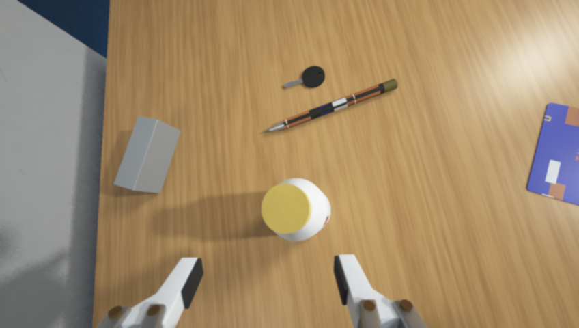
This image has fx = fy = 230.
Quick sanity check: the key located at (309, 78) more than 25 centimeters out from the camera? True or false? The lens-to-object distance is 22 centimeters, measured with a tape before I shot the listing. False.
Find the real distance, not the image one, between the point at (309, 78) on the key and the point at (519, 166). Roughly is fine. 18 centimeters.
